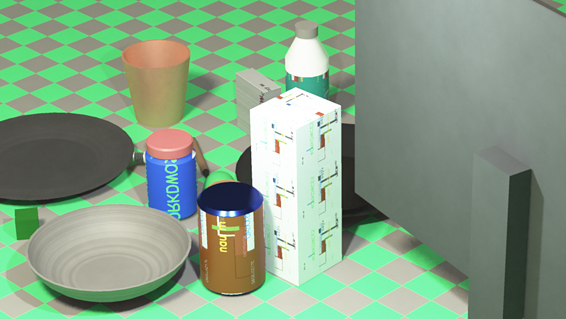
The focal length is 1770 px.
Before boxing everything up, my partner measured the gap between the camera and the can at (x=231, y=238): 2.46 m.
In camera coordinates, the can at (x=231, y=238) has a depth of 2.46 m.
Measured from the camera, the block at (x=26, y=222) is 2.64 m away.
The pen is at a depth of 2.84 m.
